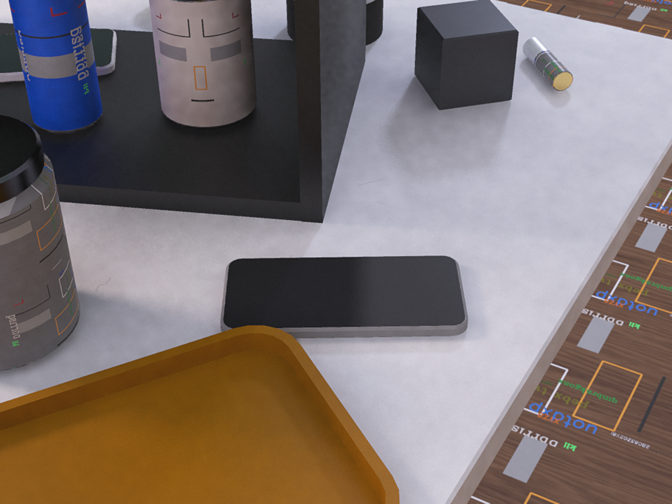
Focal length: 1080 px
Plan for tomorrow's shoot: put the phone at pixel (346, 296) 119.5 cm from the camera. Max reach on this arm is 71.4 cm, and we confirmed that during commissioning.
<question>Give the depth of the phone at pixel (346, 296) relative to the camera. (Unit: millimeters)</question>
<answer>670</answer>
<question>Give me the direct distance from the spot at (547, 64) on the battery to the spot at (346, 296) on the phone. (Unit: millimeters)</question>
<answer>340</answer>
